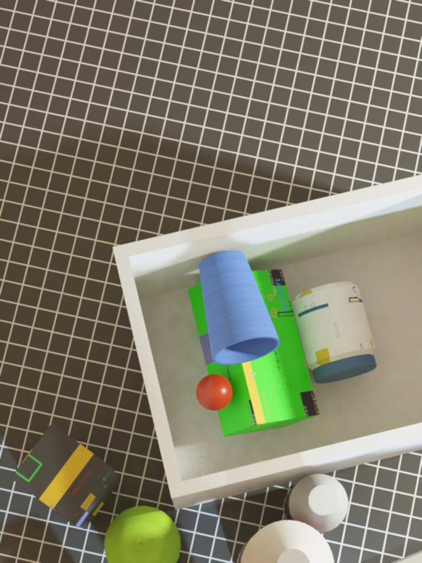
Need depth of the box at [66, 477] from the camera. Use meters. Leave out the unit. 1.39
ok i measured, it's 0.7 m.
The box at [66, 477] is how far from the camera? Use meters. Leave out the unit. 0.7
